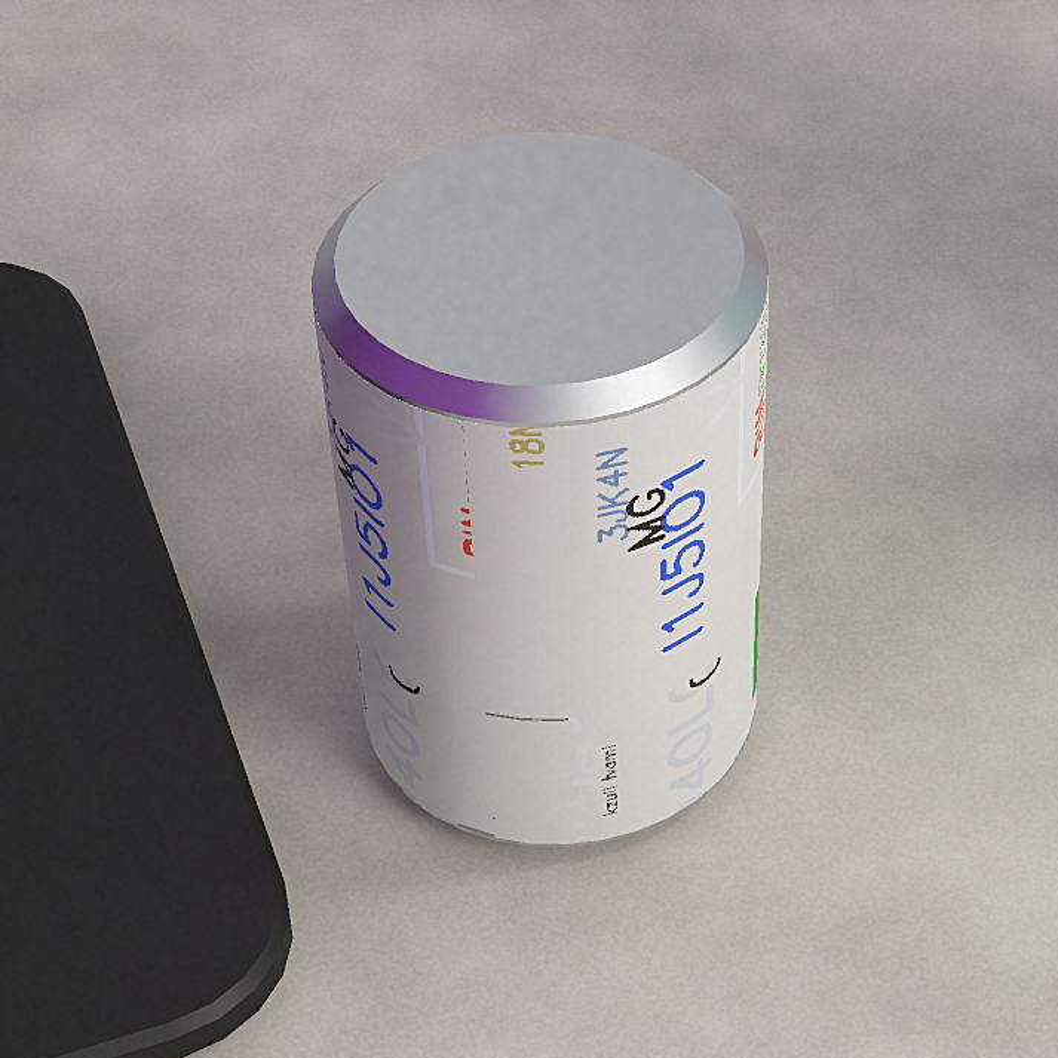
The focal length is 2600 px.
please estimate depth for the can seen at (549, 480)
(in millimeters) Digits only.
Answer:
404
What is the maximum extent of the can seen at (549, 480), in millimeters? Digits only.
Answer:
126
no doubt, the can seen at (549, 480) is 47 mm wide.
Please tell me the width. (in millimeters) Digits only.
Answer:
47
